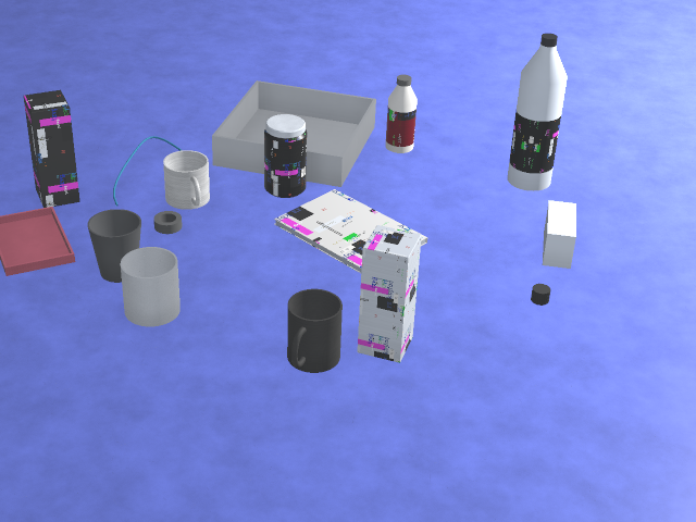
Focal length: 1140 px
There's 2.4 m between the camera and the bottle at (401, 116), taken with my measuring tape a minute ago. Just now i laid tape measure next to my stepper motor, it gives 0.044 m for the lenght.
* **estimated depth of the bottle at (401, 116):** 2.4 m
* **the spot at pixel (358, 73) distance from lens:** 2.78 m
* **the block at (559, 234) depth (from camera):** 2.07 m
